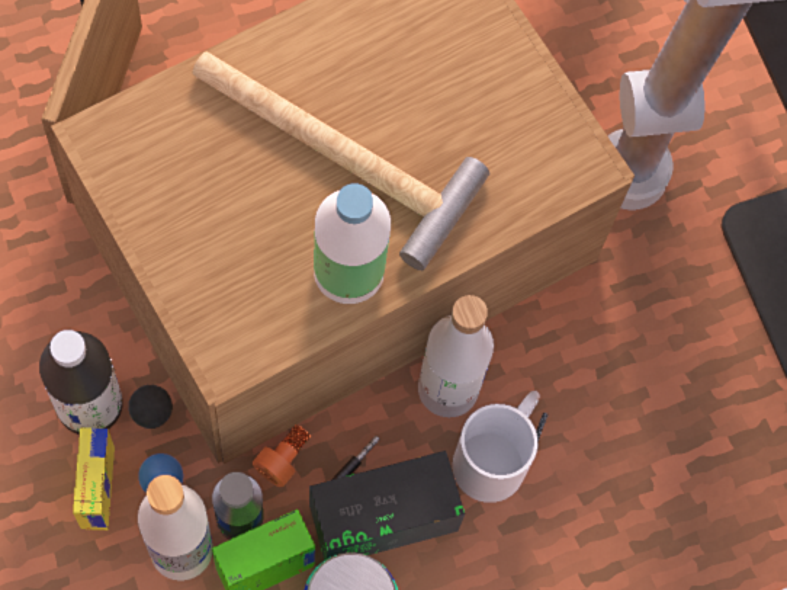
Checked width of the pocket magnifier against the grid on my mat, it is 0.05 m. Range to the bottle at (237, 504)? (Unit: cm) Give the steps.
Physical size ≈ 4.6 cm
Endpoints: (215, 513), (261, 492)
Apparent size = √((261 - 215)² + (513 - 492)²) = 51 px
Focal length ≈ 1770 px
Distance = focal length × physical size / apparent size = 1770 × 4.6 / 51 = 159.6 cm
